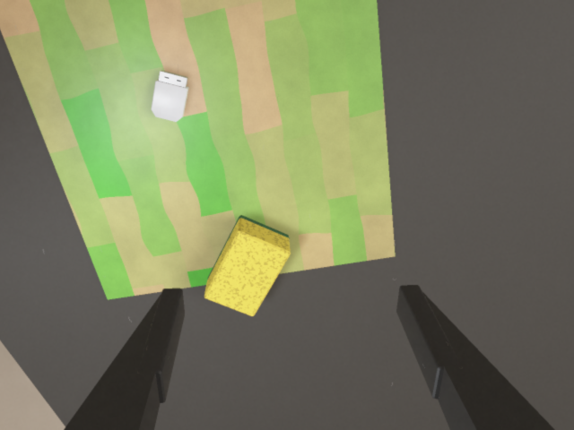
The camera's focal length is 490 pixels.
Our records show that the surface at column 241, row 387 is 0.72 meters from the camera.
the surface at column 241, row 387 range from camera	0.72 meters
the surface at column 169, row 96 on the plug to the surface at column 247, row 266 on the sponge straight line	0.212 meters
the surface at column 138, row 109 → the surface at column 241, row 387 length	0.43 meters
